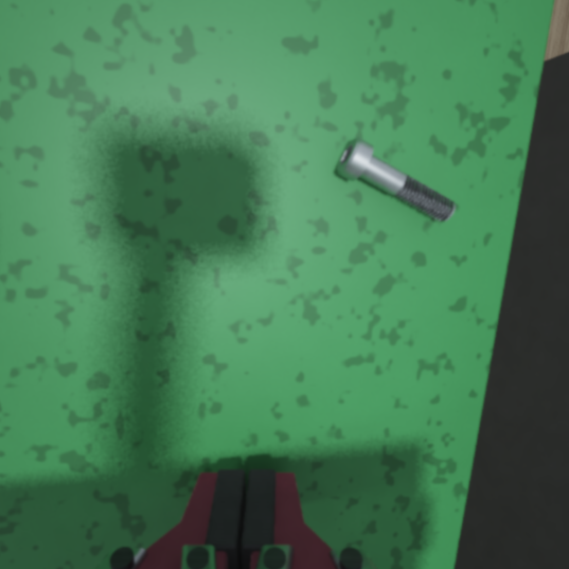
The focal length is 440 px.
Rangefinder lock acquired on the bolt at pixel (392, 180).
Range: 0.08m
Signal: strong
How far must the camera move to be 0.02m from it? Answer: 0.06m.
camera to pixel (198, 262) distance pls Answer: 0.08m.
